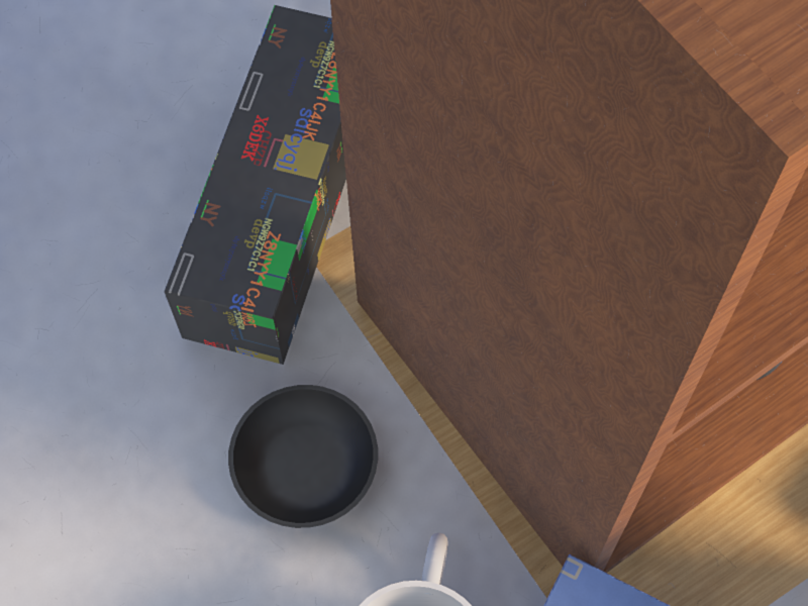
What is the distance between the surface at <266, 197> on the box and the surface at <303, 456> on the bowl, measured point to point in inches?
Estimated: 6.3in.
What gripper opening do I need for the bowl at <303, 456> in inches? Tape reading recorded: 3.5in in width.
3.5in
